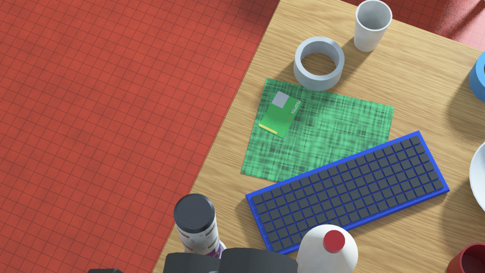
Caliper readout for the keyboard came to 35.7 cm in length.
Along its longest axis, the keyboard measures 35.7 cm.
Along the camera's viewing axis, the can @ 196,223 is 92.7 cm out.
